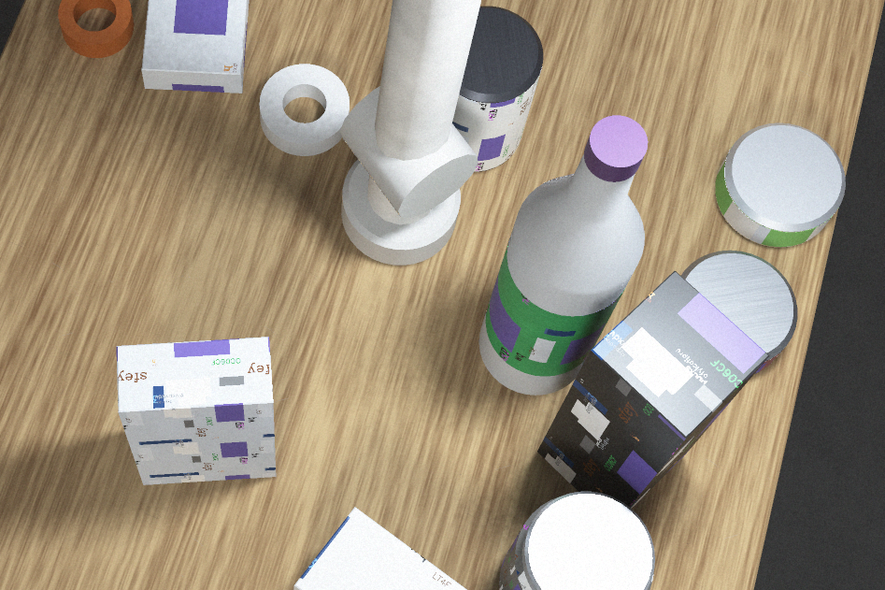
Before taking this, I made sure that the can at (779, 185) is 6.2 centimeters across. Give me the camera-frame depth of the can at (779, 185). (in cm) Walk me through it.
True size ≈ 6.2 cm (your figure)
Opposite edges: (729, 151), (830, 218)
Size in the image = sqrt((830 - 729)^2 + (218 - 151)^2) = 121 px
Focal length ≈ 1550 px
Depth = focal length * true size / size in the image = 1550 * 6.2 / 121 = 79.4 cm
